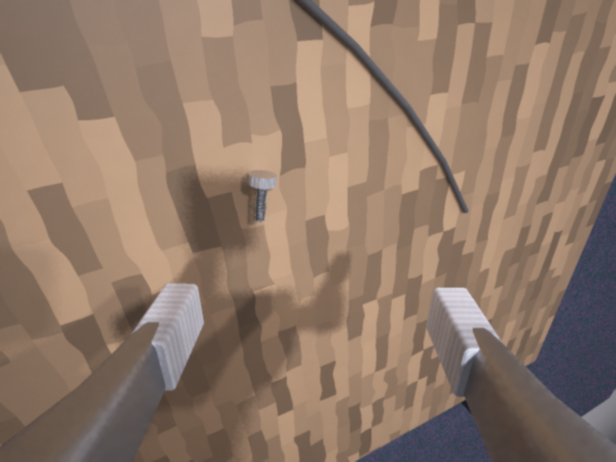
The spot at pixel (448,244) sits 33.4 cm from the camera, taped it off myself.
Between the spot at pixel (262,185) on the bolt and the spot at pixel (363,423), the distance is 36.5 cm.
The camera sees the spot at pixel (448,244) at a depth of 33.4 cm.
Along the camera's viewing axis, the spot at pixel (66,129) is 16.6 cm out.
